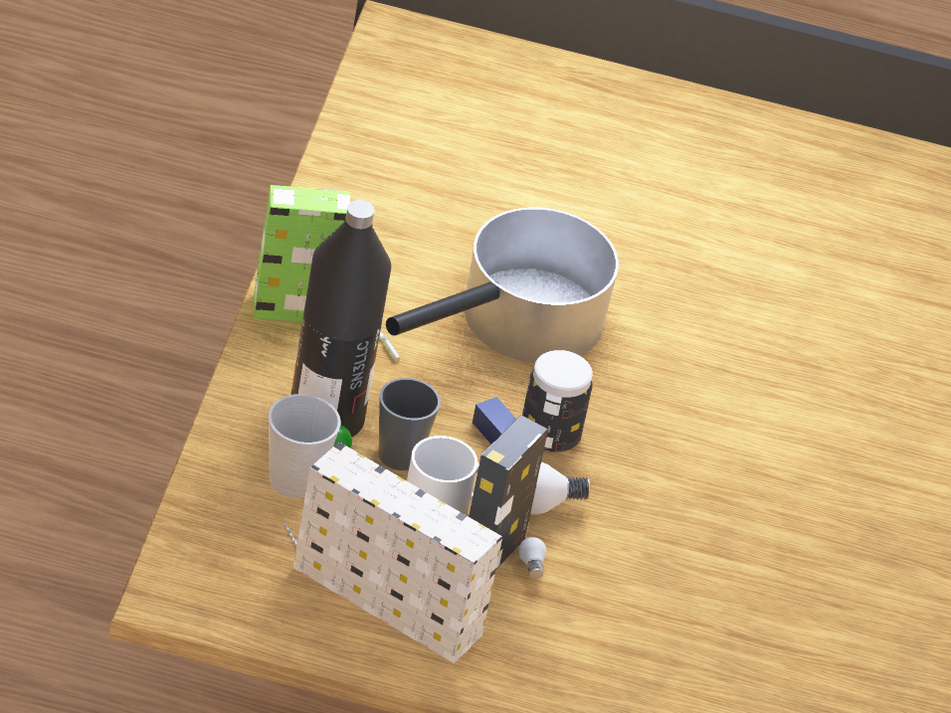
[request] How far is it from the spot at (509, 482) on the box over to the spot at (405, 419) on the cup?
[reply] 19 cm
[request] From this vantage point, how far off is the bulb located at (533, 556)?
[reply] 510 cm
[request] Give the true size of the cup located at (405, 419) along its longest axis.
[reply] 10 cm
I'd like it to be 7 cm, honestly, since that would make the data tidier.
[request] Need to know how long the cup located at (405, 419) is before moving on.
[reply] 10 cm
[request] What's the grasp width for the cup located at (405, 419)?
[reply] 6 cm
